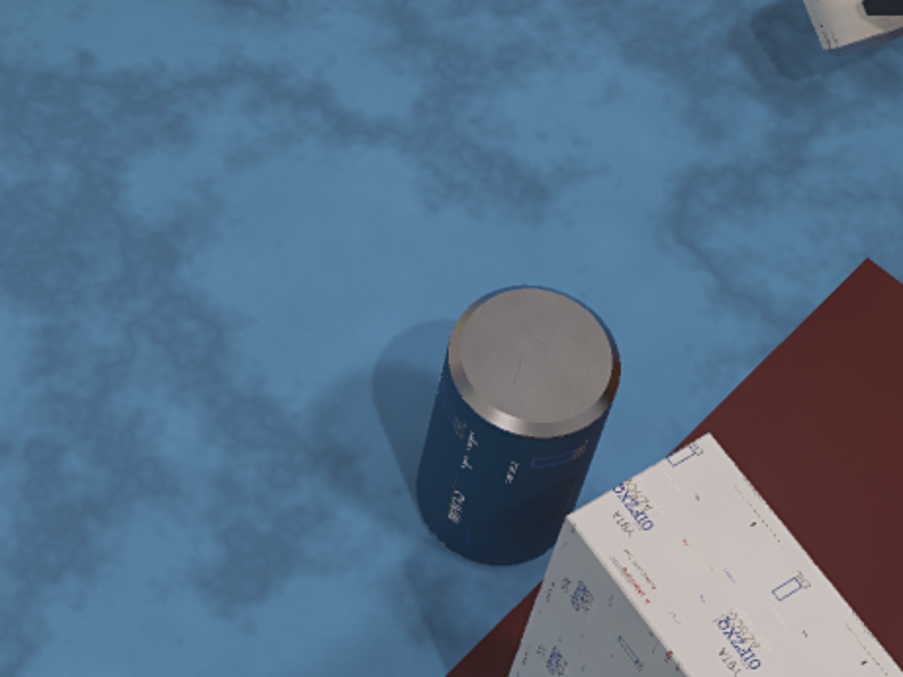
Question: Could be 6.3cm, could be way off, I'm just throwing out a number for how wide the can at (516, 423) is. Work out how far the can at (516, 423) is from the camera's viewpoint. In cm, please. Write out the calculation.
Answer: Actual span ~ 6.3 cm
Edges: (435, 399), (593, 452)
Apparent span = sqrt((593 - 435)**2 + (452 - 399)**2) = 167 px
Focal length ~ 2450 px
Distance = focal length * actual span / apparent span = 2450 * 6.3 / 167 = 92.4 cm
